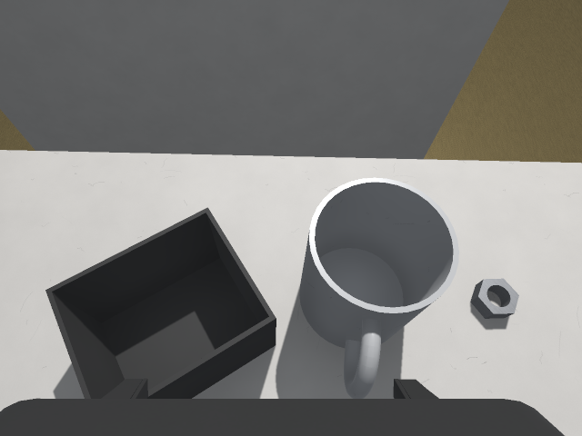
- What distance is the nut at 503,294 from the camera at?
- 12 inches
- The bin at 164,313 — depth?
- 11.5 inches
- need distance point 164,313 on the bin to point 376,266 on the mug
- 6.4 inches
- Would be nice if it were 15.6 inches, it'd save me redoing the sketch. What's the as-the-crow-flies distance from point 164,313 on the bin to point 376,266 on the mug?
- 6.4 inches
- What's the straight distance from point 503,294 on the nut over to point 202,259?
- 8.8 inches
